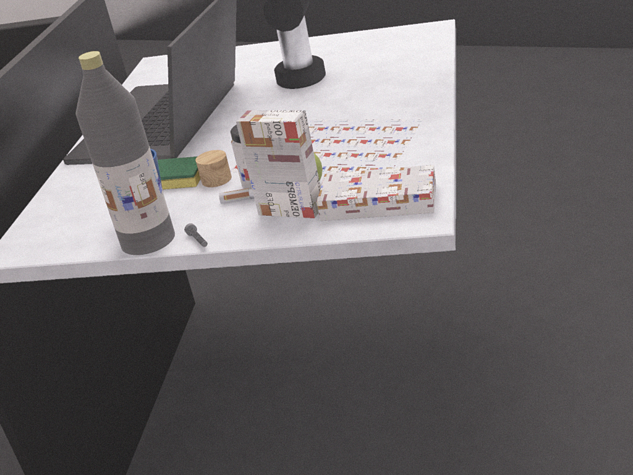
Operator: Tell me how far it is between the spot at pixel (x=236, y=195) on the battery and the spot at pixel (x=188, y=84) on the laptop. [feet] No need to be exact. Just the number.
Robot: 1
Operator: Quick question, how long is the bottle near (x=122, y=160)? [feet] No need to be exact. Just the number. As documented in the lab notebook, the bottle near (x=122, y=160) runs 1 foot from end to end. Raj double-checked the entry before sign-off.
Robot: 1
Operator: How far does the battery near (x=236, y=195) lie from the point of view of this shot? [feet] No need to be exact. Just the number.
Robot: 5
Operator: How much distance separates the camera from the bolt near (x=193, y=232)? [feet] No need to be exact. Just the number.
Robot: 4
